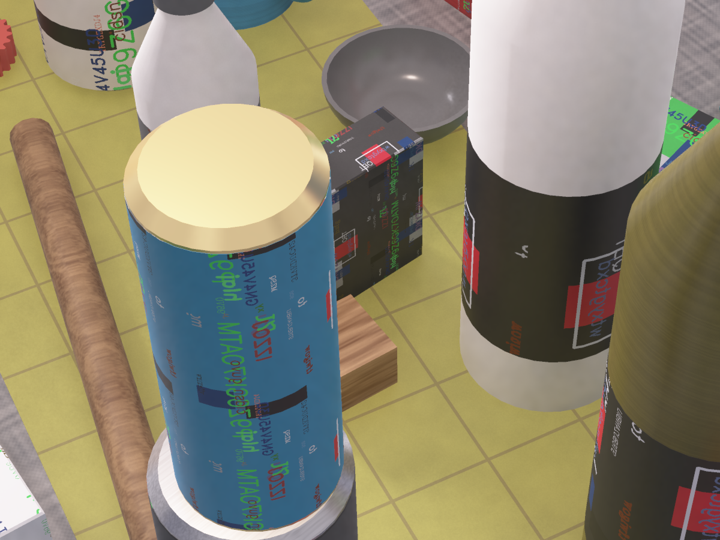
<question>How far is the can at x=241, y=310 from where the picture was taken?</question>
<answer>roughly 430 mm</answer>
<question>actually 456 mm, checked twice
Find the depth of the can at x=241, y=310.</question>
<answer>456 mm</answer>
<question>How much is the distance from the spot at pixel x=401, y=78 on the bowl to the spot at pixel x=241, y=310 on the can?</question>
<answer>roughly 623 mm</answer>
